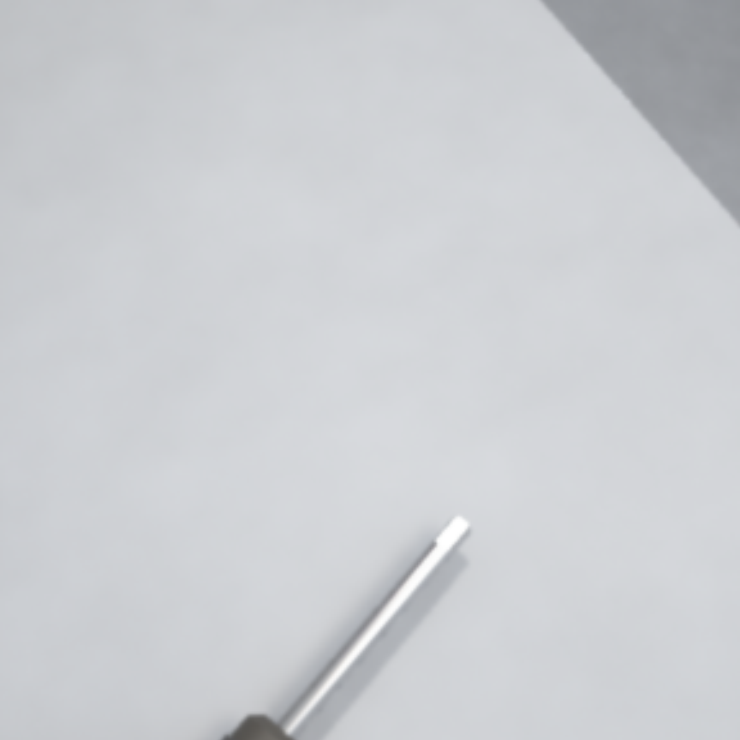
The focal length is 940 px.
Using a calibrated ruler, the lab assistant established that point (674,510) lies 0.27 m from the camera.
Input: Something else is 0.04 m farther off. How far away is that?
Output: 0.31 m
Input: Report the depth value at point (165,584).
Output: 0.261 m
